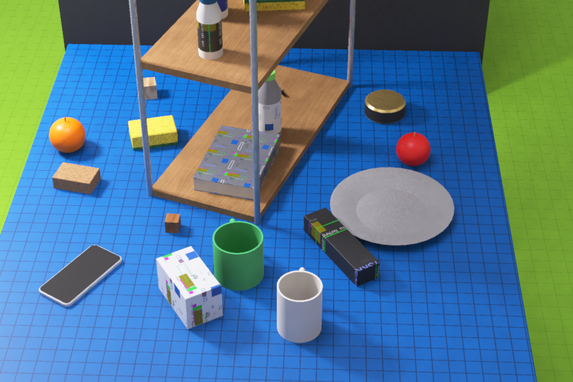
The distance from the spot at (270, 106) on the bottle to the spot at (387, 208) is 0.31 m.
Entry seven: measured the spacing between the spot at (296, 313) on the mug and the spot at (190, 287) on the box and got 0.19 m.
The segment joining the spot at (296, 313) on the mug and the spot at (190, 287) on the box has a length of 0.19 m.
